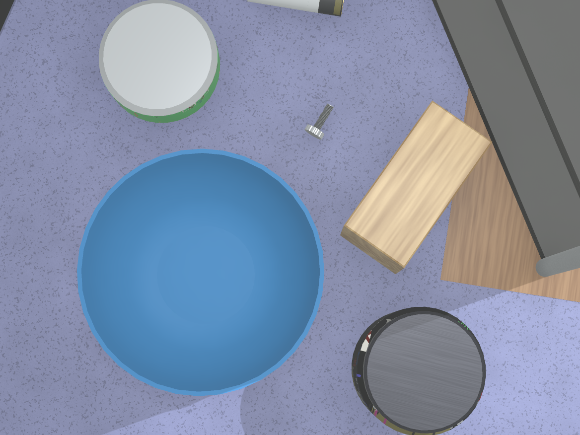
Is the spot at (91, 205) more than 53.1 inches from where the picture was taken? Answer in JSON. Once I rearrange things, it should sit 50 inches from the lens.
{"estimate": false}

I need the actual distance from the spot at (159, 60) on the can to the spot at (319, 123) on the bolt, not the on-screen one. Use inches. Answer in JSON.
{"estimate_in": 4.9}

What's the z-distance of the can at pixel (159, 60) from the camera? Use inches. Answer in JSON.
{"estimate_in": 33}

